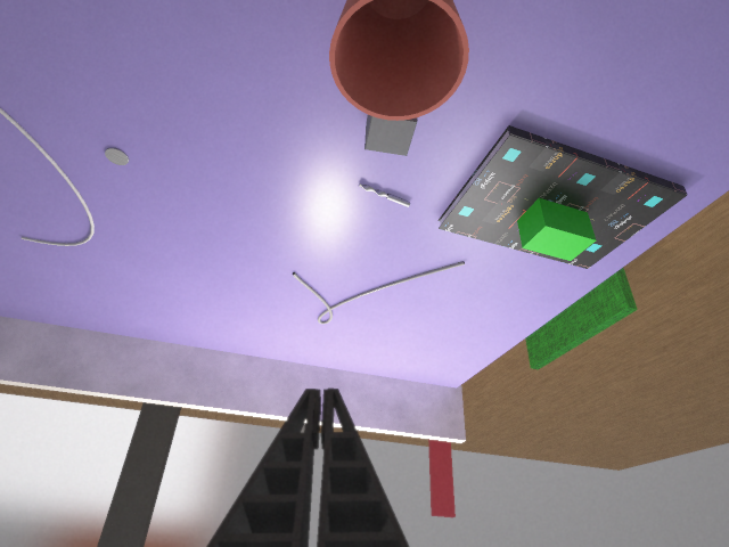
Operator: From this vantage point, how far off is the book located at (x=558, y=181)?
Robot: 0.44m
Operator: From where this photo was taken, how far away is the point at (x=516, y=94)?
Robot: 0.378m
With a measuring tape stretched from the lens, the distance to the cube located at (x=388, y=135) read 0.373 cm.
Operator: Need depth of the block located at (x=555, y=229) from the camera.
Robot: 0.442m
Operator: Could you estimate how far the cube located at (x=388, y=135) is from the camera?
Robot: 0.373 cm can't be right. It looks like about 0.373m.
